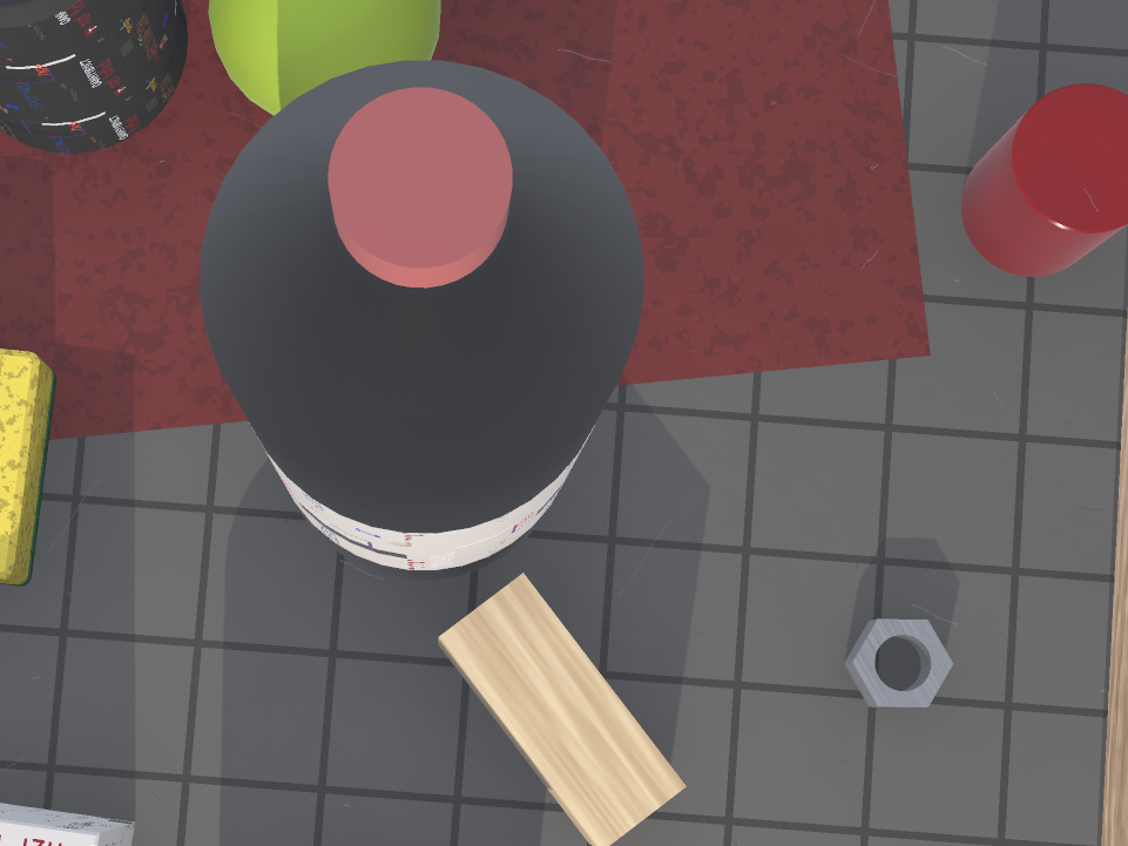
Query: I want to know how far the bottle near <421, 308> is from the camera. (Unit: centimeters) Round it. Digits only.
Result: 38
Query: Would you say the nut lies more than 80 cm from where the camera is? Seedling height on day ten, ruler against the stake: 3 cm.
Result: No.
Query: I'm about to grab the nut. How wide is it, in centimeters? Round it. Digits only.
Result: 3
